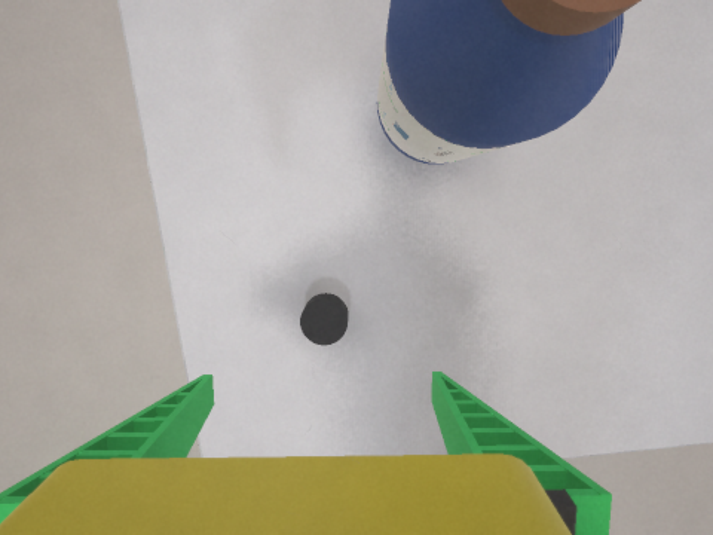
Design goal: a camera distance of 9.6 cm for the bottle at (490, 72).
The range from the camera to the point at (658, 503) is 130.8 cm.
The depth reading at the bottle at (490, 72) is 11.7 cm.
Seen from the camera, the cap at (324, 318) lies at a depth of 26.9 cm.
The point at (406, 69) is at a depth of 13.6 cm.
